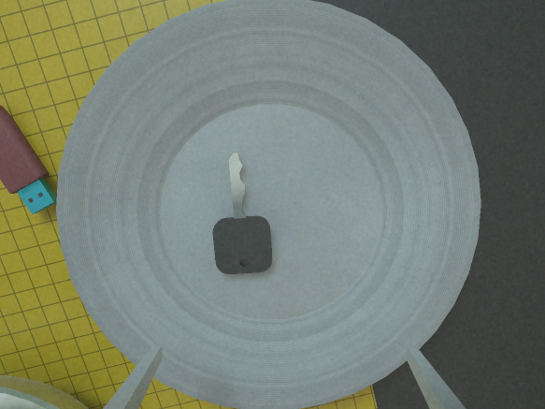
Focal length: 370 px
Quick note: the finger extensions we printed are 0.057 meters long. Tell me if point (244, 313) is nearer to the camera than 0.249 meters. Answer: yes
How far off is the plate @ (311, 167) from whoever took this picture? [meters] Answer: 0.17
